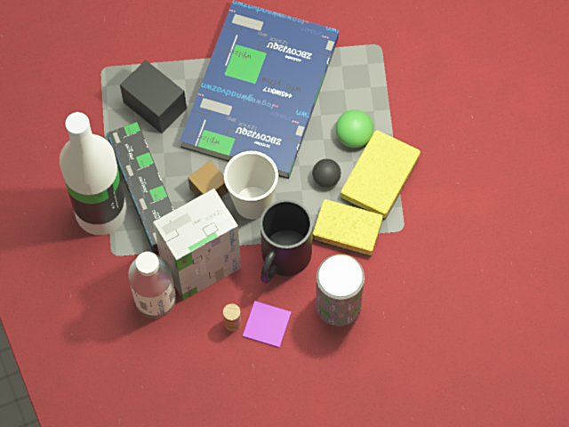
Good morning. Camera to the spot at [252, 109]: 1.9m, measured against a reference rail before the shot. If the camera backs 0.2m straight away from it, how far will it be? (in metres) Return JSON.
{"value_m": 2.1}
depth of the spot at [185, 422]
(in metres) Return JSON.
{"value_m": 1.78}
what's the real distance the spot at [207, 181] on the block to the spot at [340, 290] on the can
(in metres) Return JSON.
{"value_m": 0.21}
